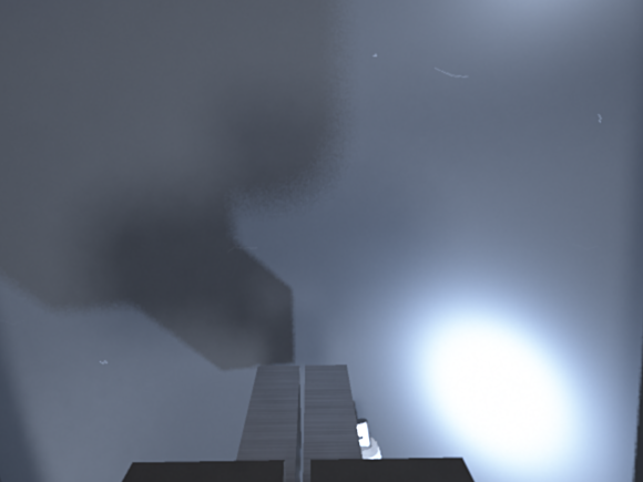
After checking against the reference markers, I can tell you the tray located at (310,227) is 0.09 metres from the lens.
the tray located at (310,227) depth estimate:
0.09 metres
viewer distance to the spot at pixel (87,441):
0.09 metres
